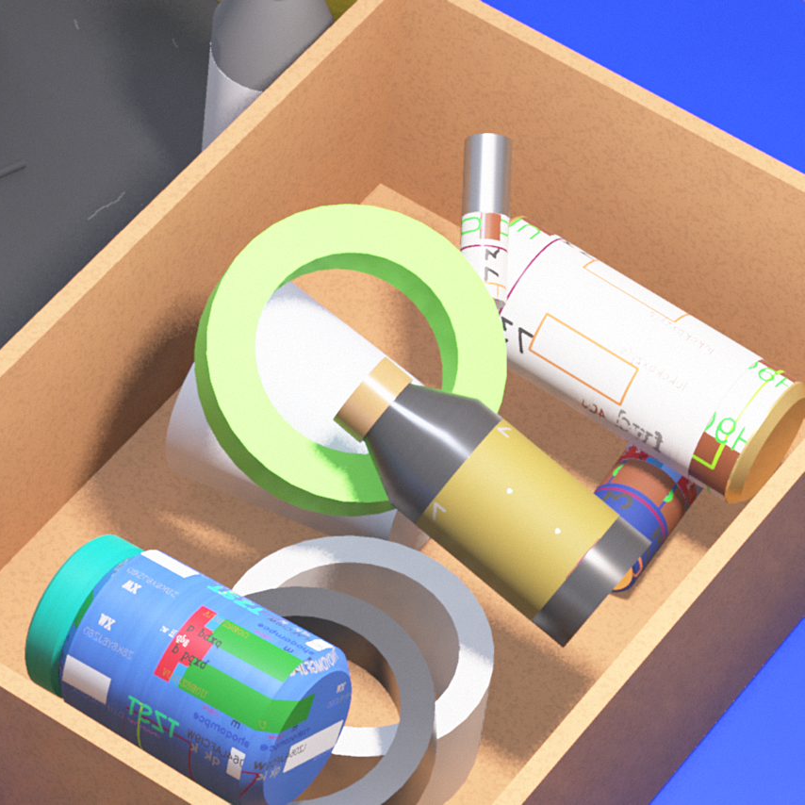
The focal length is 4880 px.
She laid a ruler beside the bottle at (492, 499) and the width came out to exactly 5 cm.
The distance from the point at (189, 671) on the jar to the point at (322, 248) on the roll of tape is 21 cm.
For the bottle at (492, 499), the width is 5 cm.
